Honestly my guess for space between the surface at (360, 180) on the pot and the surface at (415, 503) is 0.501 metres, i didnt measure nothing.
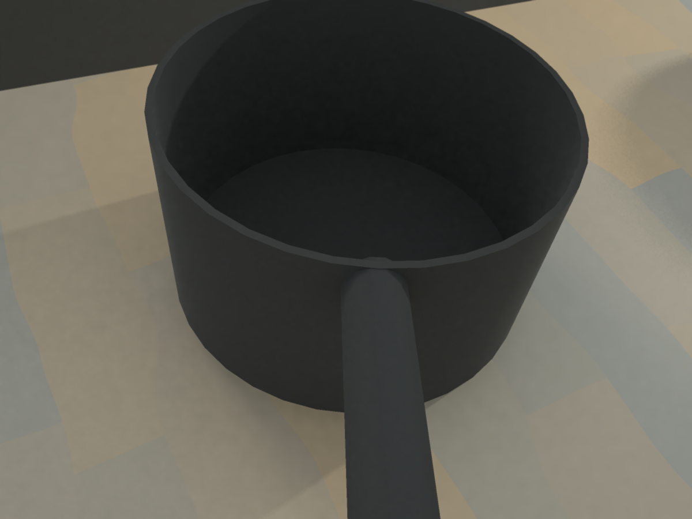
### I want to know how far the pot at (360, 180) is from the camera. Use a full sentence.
Measured from the camera, the pot at (360, 180) is 0.387 metres away.

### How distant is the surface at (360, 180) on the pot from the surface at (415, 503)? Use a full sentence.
Going straight from the surface at (360, 180) on the pot to the surface at (415, 503) covers 0.244 metres.

